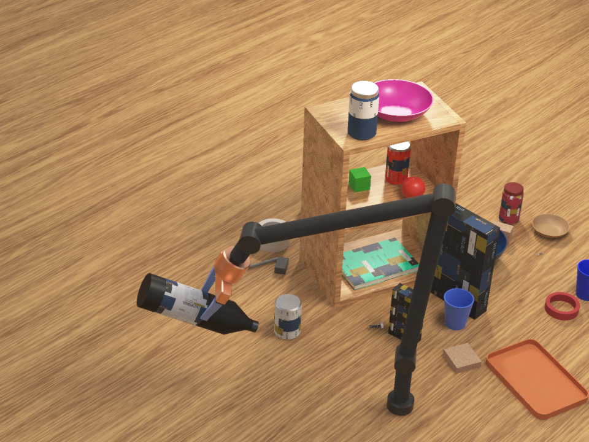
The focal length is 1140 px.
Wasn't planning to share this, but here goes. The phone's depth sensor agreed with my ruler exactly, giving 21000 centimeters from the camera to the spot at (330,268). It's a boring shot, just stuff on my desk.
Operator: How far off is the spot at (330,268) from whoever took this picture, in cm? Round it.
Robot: It looks closer to 322 centimeters, so I'd double-check that 21000 centimeters.
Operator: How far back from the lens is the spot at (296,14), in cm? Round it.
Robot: It's roughly 477 centimeters from the lens.
